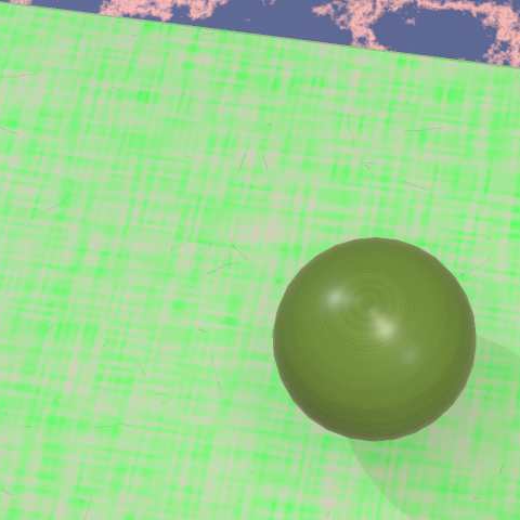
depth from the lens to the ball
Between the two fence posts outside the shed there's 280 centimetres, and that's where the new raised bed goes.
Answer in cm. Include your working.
Real size ≈ 7.1 cm
Edge pixels: (302, 267), (446, 411)
Size in the image = √((446 - 302)² + (411 - 267)²) = 204 px
Focal length ≈ 1500 px
Depth = focal length · real size / size in the image = 1500 · 7.1 / 204 = 52.2 cm
